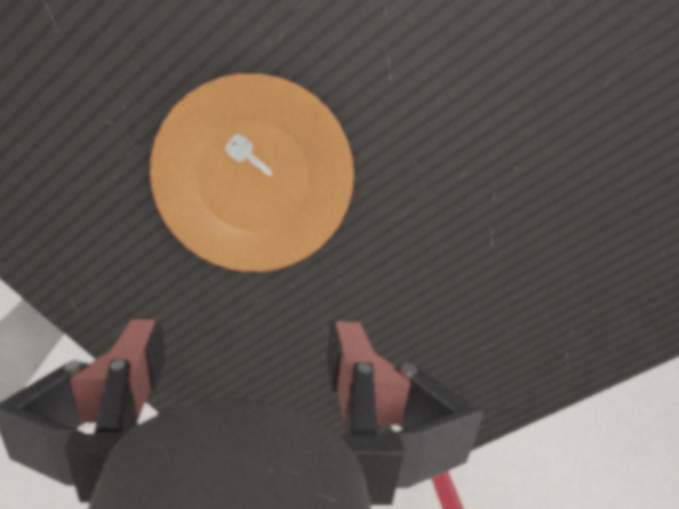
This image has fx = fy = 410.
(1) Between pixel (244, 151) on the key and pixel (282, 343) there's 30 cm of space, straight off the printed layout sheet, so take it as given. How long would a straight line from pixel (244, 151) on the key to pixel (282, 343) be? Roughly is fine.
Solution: That's given as 30 cm.
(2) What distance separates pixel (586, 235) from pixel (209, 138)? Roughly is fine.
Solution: I get 51 cm.
